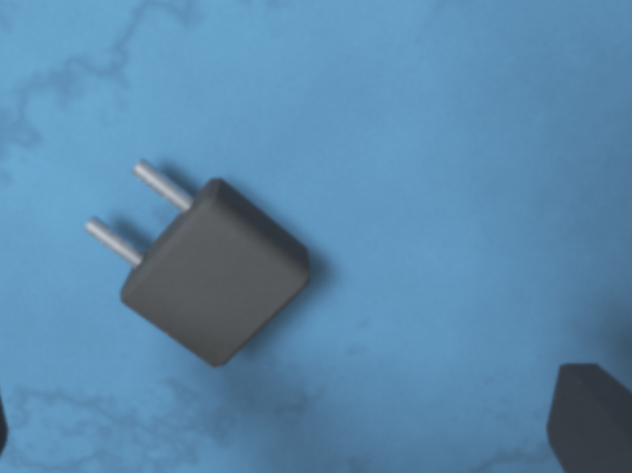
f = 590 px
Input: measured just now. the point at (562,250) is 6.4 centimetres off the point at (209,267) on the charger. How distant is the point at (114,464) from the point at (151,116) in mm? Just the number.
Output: 79
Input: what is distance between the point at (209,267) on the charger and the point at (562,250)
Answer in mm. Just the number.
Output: 64
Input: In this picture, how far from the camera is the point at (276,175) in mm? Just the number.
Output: 102
